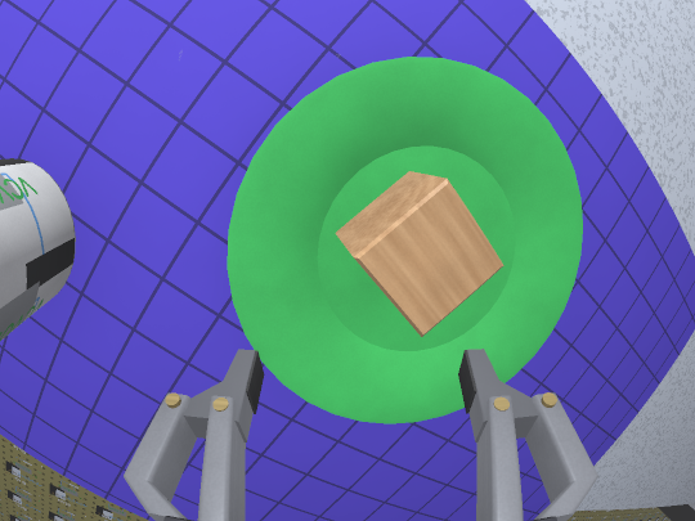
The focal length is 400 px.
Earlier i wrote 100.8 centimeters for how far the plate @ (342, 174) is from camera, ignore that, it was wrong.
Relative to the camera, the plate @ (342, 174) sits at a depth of 17.1 centimeters.
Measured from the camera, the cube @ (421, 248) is 14.2 centimeters away.
